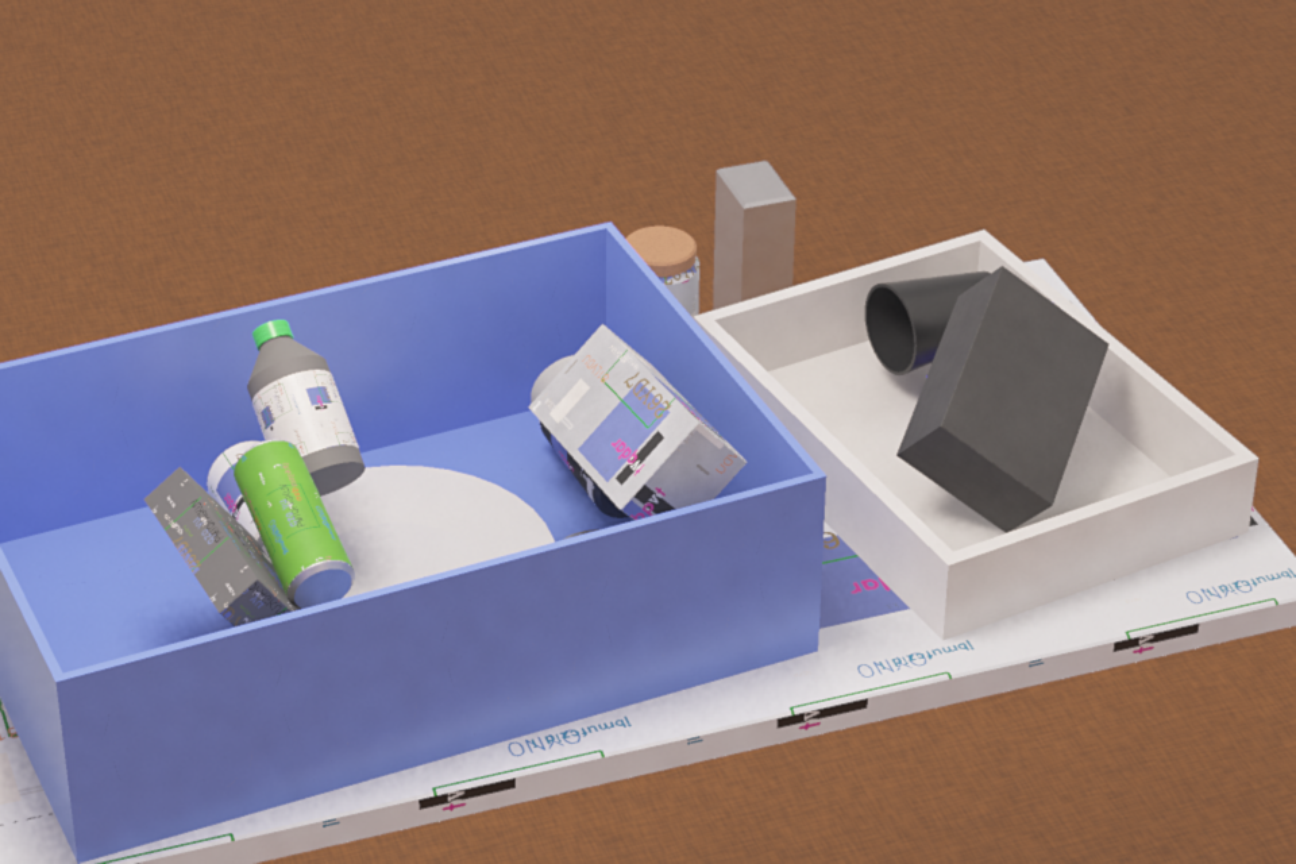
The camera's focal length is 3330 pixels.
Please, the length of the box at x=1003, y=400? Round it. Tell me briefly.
close to 0.2 m

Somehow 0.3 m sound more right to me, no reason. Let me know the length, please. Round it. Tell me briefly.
I'd say 0.2 m.

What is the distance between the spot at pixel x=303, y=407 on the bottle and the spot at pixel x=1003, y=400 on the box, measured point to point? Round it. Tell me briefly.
I get 0.6 m.

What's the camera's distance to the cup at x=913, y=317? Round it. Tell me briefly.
It's 2.8 m away.

